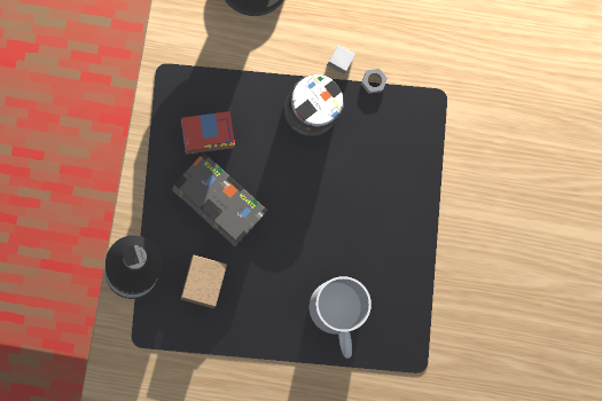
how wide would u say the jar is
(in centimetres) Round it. 8
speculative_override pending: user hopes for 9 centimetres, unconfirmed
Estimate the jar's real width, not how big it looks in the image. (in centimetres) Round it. 8
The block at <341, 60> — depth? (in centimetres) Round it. 276
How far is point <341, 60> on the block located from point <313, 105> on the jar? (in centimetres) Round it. 11
